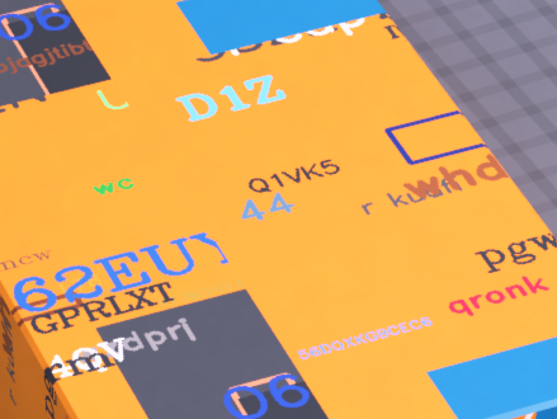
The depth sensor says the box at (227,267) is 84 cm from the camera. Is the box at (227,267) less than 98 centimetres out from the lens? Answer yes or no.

yes

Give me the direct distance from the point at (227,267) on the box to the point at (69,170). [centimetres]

4.8 centimetres

